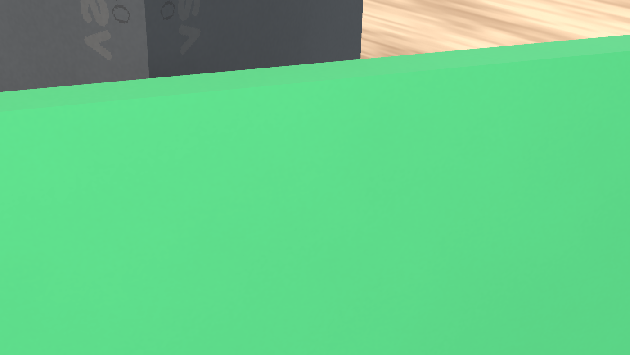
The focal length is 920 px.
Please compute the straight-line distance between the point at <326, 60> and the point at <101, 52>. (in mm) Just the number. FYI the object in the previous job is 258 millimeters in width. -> 57
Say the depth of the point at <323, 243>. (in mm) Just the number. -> 143
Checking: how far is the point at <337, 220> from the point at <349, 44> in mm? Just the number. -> 62
